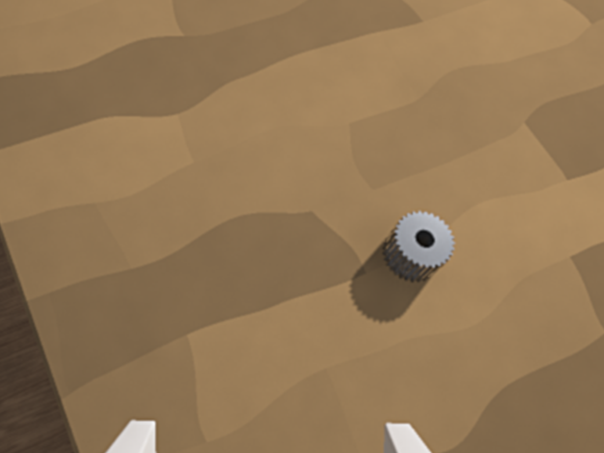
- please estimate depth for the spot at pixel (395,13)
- 36.8 centimetres
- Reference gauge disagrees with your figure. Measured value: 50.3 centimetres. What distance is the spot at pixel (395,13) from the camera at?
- 50.3 centimetres
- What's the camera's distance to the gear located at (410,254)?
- 37.2 centimetres
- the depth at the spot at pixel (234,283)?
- 37.1 centimetres
